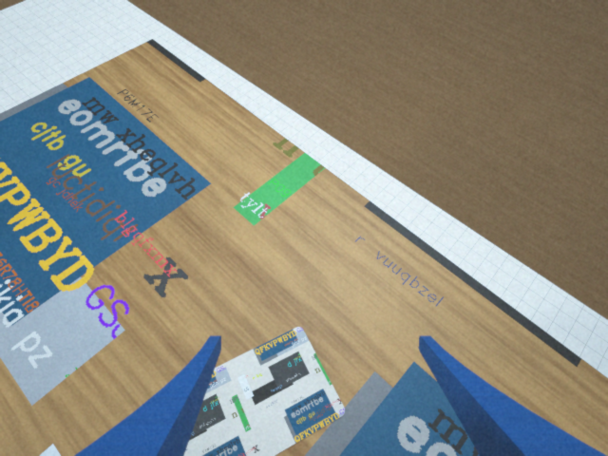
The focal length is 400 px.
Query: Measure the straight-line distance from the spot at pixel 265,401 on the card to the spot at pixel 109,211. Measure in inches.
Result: About 6.5 inches.
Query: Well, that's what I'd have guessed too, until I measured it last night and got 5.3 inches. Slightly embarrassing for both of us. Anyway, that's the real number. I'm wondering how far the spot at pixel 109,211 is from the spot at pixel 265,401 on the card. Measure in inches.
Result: I get 5.3 inches.
